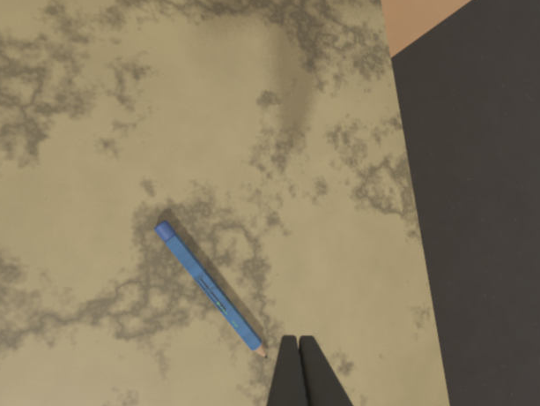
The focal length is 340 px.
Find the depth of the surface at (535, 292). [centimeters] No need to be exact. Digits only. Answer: 51
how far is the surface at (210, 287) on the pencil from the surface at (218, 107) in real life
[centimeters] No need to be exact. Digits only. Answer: 11
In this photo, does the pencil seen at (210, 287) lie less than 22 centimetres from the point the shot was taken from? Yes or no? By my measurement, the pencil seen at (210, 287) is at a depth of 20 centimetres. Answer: yes
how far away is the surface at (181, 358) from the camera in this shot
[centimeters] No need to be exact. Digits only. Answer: 20
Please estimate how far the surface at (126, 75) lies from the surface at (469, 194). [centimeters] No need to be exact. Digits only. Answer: 62
